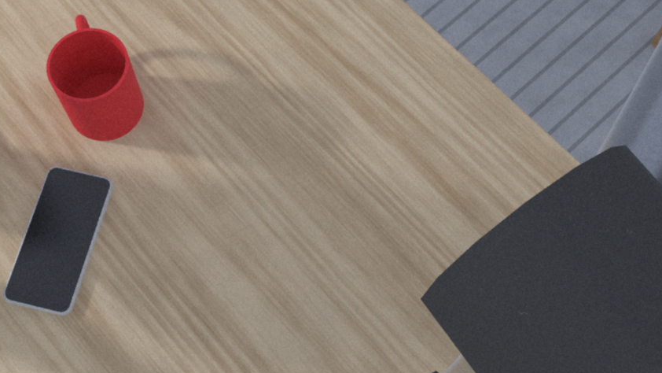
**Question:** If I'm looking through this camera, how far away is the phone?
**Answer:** 95.1 centimeters

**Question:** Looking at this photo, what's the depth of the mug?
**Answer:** 102.7 centimeters

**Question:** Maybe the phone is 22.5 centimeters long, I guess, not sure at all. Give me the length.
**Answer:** 14.1 centimeters

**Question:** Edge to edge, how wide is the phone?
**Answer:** 7 centimeters

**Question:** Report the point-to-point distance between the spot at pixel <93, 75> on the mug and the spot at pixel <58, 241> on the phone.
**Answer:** 18.2 centimeters

